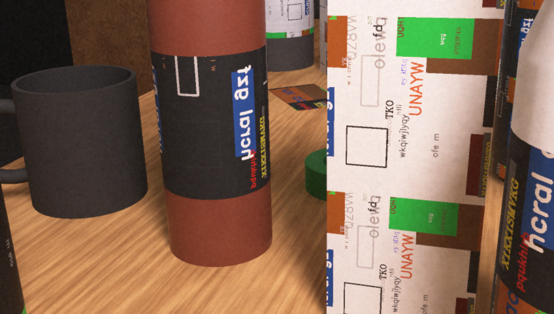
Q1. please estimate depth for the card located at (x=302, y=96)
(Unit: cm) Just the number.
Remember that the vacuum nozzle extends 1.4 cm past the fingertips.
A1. 65.3

